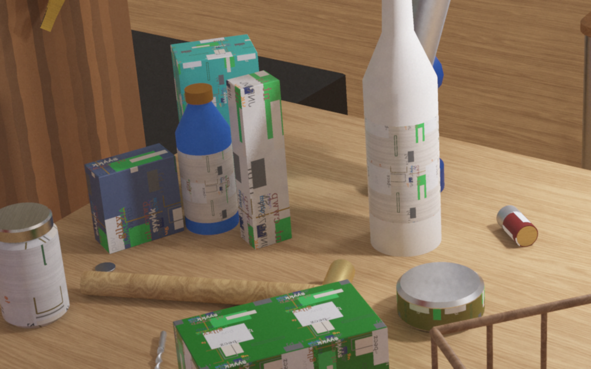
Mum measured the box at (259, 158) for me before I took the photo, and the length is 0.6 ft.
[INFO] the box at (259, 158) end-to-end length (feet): 0.6
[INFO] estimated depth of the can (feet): 4.2
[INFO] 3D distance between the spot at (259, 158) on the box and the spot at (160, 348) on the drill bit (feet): 0.8
